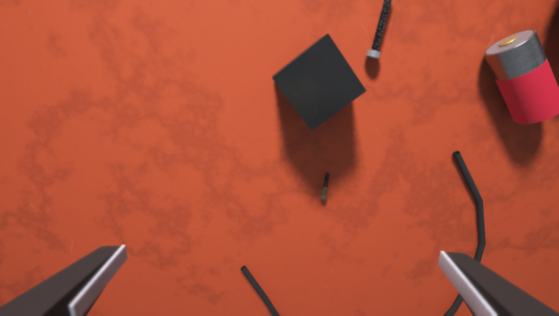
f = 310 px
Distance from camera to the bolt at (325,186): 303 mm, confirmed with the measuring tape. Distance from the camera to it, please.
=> 303 mm
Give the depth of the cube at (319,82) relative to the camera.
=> ~229 mm
